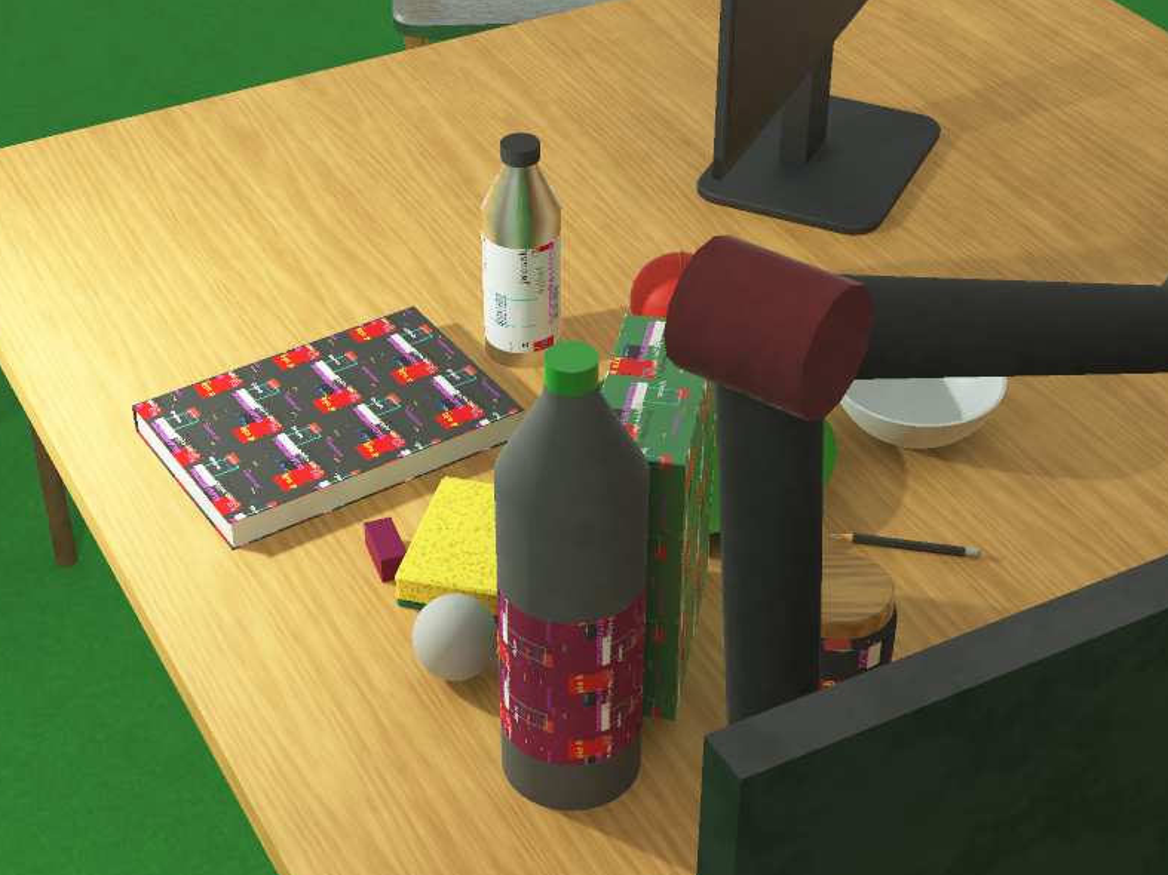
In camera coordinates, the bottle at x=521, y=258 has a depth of 1.61 m.
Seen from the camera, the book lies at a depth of 1.57 m.
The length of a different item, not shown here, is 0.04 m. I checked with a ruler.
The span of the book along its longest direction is 0.25 m.
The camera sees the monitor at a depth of 1.73 m.
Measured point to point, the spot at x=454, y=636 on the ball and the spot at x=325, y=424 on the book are 0.28 m apart.
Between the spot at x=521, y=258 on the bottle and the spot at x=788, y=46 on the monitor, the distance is 0.31 m.
